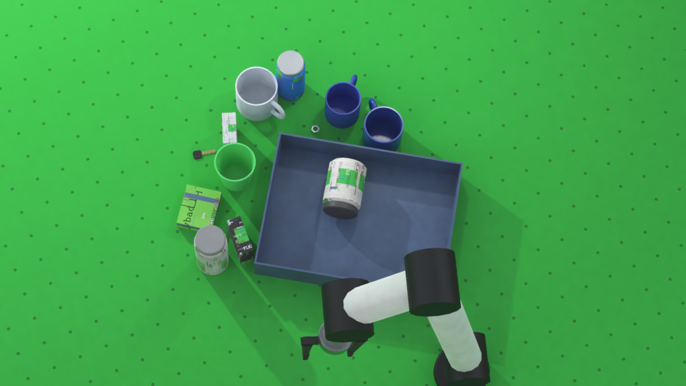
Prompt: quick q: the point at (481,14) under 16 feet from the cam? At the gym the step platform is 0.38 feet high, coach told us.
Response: yes

